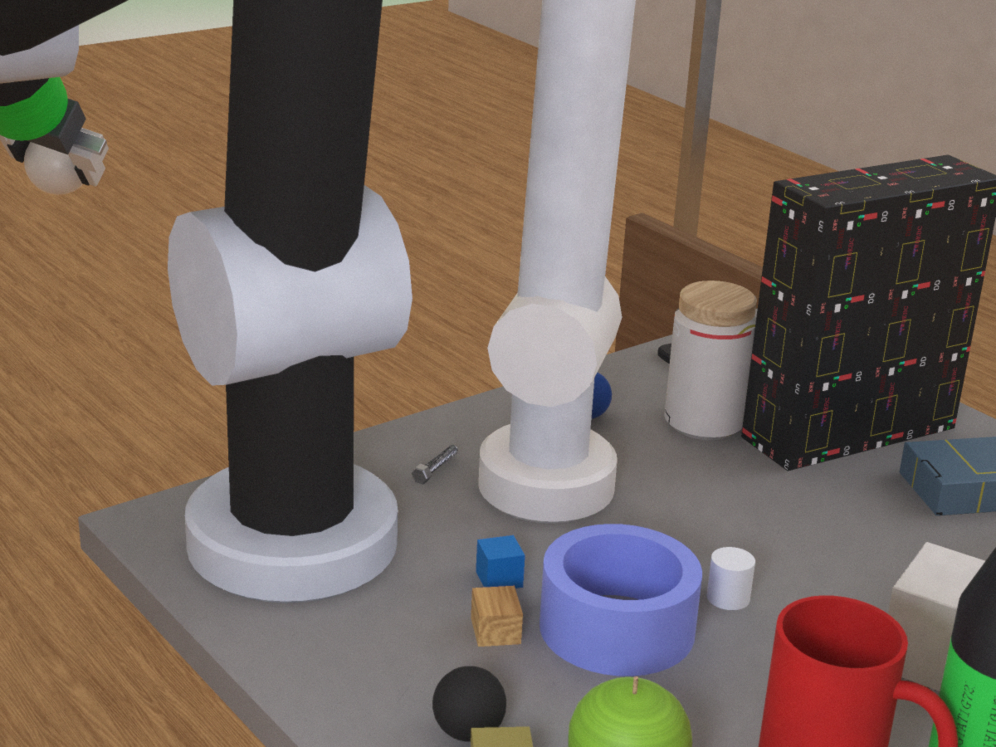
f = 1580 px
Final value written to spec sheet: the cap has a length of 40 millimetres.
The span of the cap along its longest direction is 40 millimetres.
